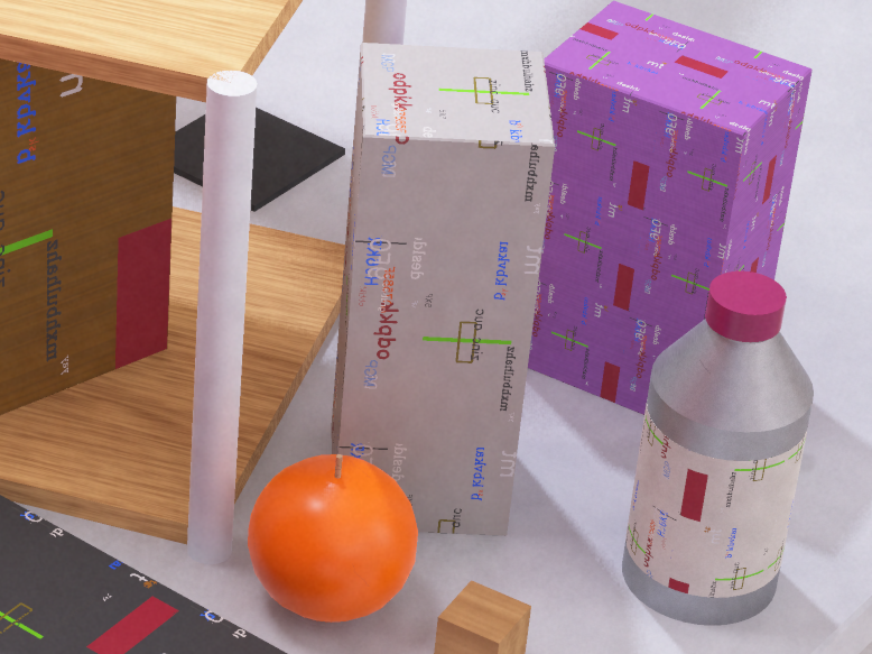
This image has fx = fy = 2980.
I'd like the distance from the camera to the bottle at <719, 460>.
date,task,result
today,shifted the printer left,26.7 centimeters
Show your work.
Physical size: about 6.4 cm
Edge pixels: (641, 434), (800, 460)
Size in the image = sqrt((800 - 641)^2 + (460 - 434)^2) = 161 px
Distance = focal length * physical size / size in the image = 2980 * 6.4 / 161 = 118.5 cm
